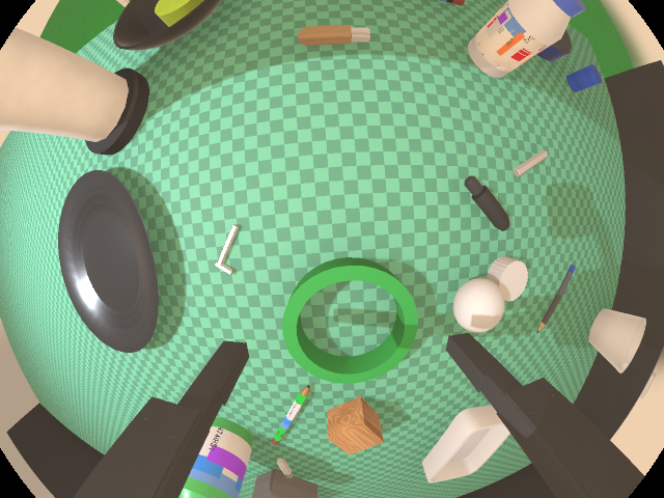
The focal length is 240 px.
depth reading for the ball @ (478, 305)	142 mm
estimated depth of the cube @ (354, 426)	164 mm
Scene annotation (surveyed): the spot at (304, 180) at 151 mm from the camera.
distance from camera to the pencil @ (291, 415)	177 mm
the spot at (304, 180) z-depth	151 mm
